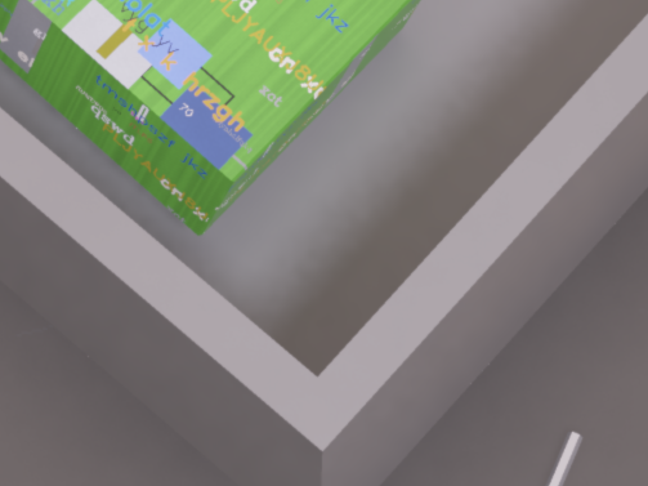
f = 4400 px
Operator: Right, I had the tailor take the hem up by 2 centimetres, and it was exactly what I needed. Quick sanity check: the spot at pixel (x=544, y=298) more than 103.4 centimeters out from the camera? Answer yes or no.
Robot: yes
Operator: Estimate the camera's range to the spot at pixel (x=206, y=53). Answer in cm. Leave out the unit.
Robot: 122.5
